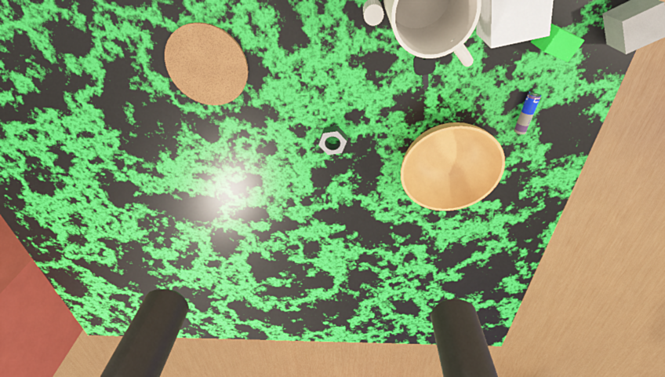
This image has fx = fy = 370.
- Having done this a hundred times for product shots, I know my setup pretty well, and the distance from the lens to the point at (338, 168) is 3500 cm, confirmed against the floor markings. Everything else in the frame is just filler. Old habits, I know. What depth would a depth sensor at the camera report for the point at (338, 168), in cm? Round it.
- Roughly 52 cm. The 3500 cm figure must have the wrong number or unit.
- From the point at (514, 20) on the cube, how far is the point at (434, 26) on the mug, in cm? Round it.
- 8 cm
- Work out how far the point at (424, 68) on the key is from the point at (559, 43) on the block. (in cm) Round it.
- 14 cm
